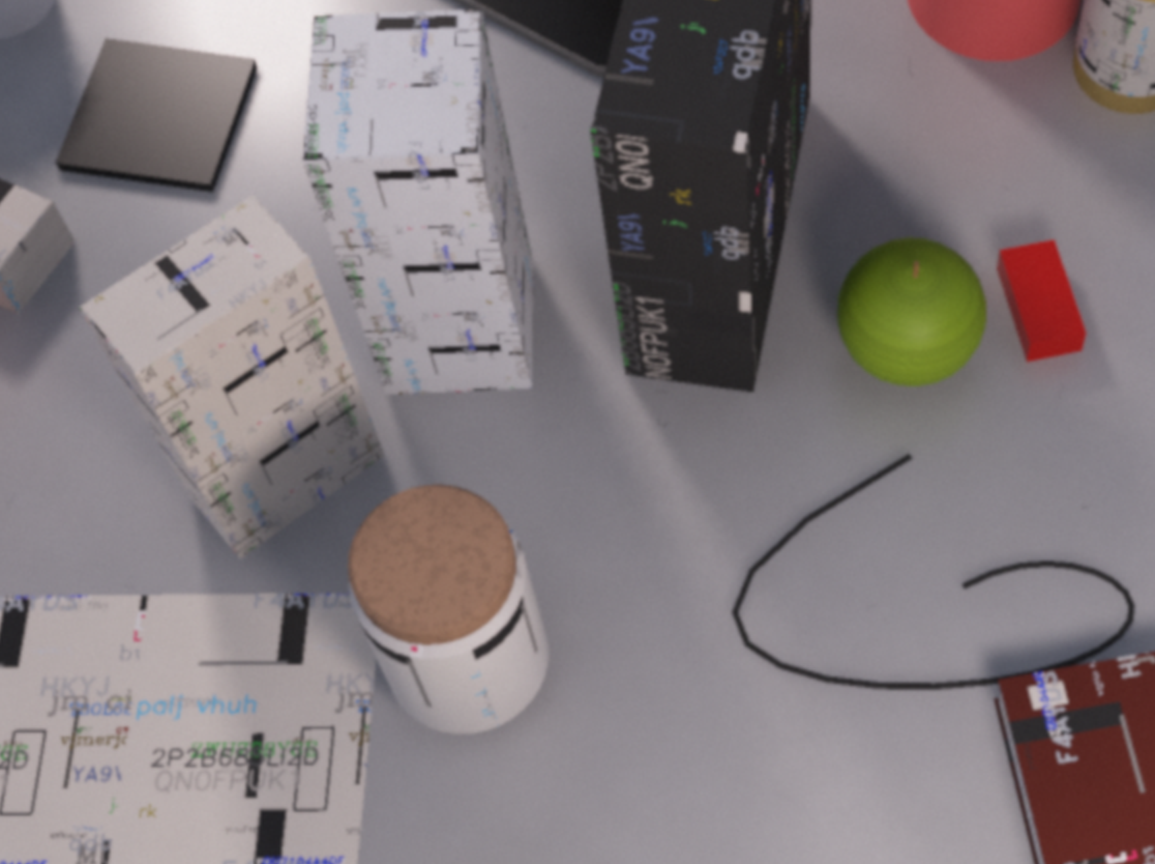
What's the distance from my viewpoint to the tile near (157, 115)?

It's roughly 1027 mm from the lens.

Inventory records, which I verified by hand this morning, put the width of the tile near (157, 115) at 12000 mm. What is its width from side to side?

12000 mm can't be right. It looks like about 80 mm.

